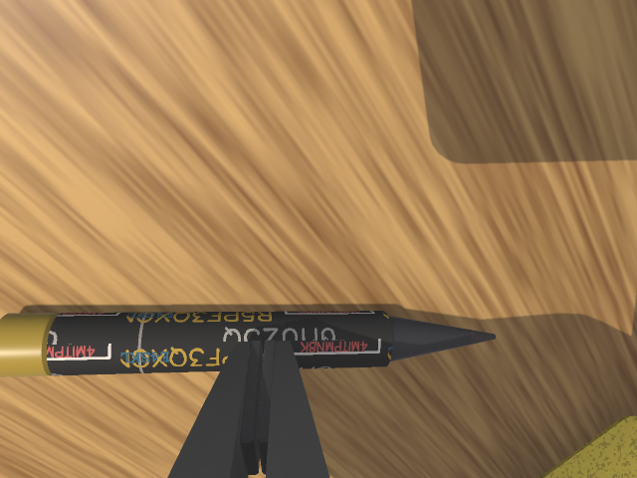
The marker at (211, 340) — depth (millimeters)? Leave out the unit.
101

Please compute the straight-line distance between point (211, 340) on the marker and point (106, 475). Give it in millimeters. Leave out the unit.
72

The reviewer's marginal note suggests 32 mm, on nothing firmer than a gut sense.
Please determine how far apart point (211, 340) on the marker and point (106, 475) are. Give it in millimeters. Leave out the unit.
72

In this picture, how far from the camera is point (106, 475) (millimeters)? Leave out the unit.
135

